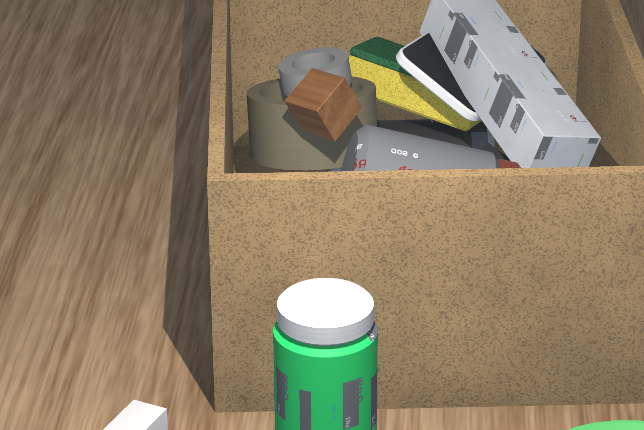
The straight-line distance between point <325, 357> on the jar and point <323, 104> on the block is 0.29 m.
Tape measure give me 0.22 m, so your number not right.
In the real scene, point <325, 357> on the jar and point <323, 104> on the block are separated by 0.22 m, point to point.
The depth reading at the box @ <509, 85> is 1.13 m.
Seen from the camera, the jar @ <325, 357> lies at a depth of 0.93 m.
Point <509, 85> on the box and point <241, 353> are 0.22 m apart.
